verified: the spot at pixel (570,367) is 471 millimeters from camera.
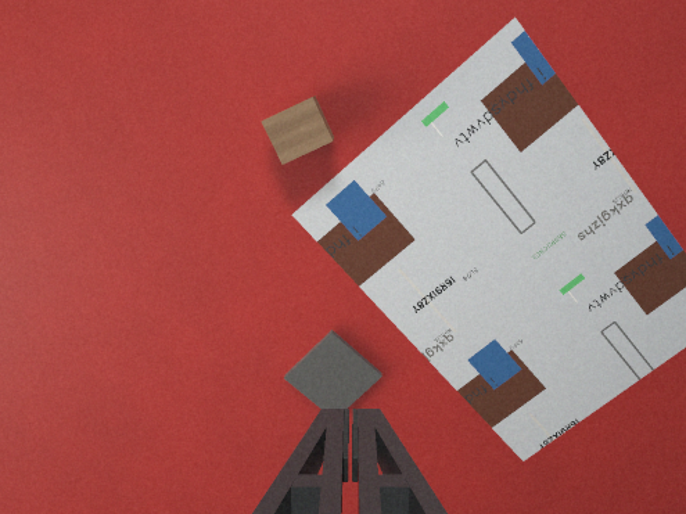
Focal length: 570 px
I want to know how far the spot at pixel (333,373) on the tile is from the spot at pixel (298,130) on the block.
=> 198 millimeters.
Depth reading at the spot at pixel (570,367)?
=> 471 millimeters.
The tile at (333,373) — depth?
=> 468 millimeters.
